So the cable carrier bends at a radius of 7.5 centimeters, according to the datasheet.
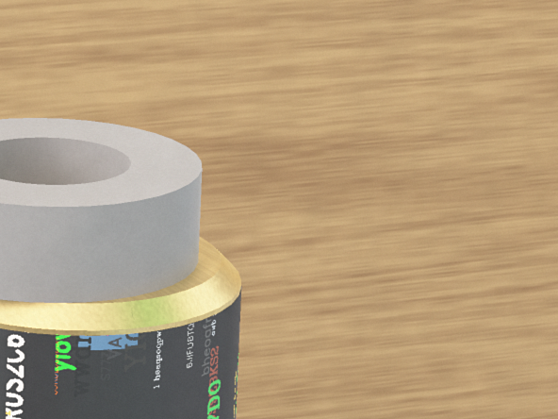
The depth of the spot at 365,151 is 371.7 centimeters.
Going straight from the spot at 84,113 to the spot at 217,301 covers 283.9 centimeters.
